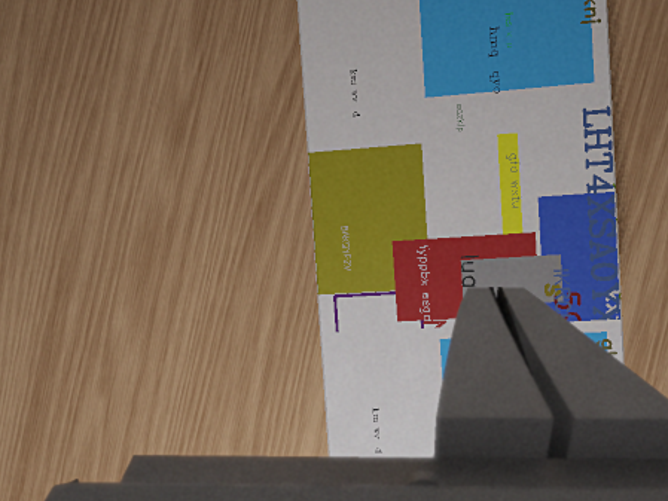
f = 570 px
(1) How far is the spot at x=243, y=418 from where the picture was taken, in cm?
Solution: 26.6 cm.
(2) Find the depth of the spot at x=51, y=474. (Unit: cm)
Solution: 28.3 cm or so.
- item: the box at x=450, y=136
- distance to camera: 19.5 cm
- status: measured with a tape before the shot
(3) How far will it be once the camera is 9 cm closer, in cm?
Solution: It works out to 10.5 cm.
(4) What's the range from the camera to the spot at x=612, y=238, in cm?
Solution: The camera is 18.8 cm from the spot at x=612, y=238.
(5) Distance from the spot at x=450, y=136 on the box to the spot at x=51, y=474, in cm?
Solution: 24.5 cm
